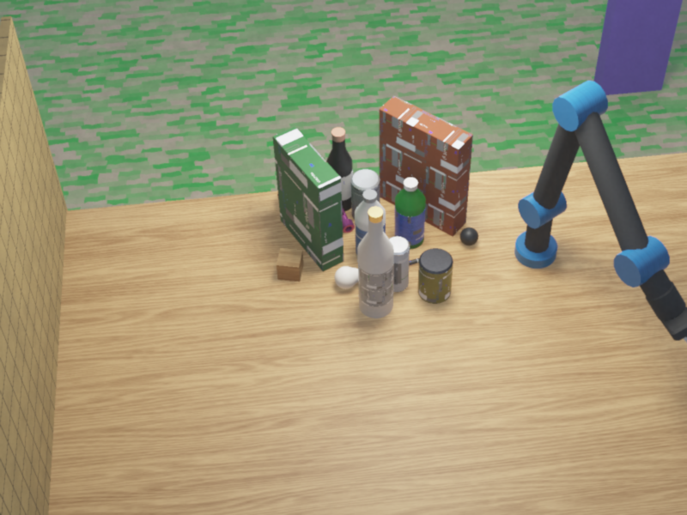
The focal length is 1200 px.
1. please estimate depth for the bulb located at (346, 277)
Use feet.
~8.7 ft
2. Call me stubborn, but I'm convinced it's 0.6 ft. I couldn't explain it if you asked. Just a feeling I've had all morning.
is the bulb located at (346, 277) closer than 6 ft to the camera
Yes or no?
no
